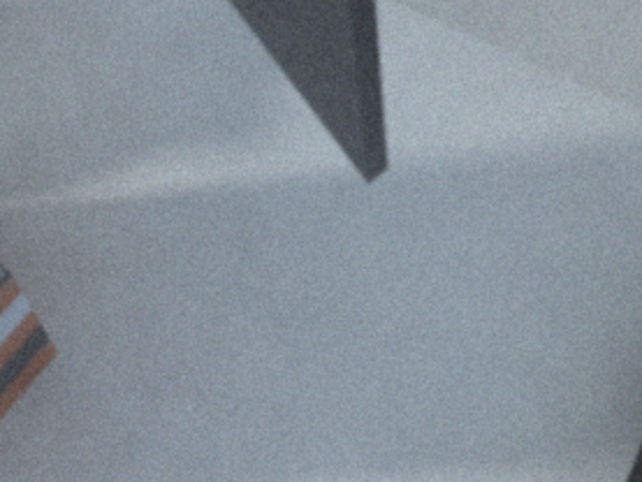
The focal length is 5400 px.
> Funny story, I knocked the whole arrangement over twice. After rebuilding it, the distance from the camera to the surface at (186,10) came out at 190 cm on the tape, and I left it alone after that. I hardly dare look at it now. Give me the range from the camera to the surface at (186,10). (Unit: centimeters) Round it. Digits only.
190
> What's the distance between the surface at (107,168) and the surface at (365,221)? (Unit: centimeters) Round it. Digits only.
9
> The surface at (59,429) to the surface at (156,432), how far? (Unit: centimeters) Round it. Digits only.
3
